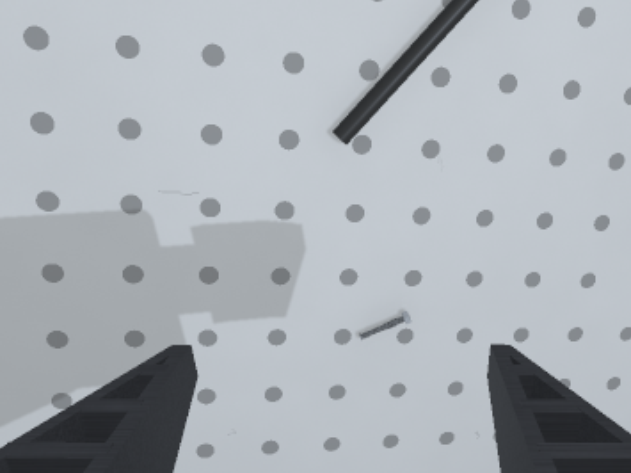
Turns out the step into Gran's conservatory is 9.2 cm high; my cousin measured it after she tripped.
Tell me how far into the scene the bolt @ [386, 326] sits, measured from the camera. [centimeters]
22.3 cm

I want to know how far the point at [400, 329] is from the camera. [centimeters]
22.8 cm

